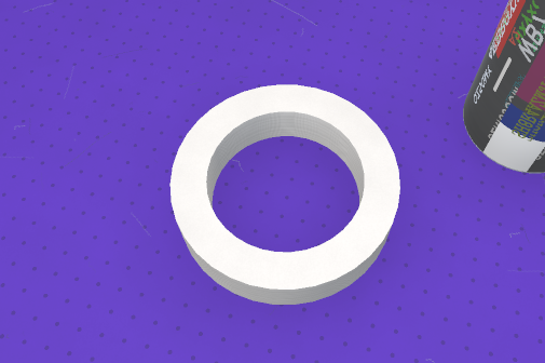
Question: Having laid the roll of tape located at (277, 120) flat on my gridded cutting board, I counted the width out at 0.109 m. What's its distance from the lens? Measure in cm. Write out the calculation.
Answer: Physical size ≈ 10.9 cm (your figure)
Opposite edges: (177, 153), (388, 232)
Size in the image = sqrt((388 - 177)^2 + (232 - 153)^2) = 225 px
Focal length ≈ 590 px
Depth = focal length * physical size / size in the image = 590 * 10.9 / 225 = 28.6 cm
